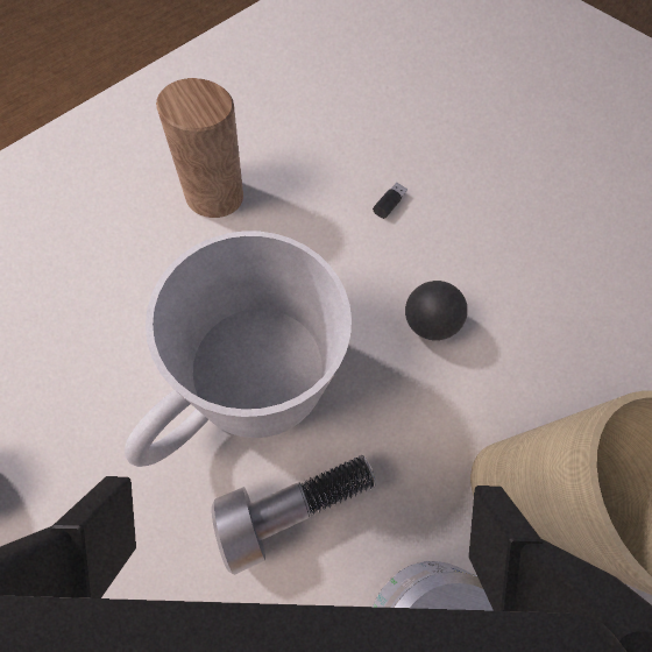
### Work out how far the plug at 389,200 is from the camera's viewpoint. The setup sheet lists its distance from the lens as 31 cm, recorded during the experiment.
It's 31 cm, as stated.

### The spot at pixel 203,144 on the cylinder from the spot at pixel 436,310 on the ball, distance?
It comes to 18.2 cm.

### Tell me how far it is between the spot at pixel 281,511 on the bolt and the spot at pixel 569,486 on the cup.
13.5 cm

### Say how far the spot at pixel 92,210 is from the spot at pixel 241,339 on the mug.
Straight line: 15.8 cm.

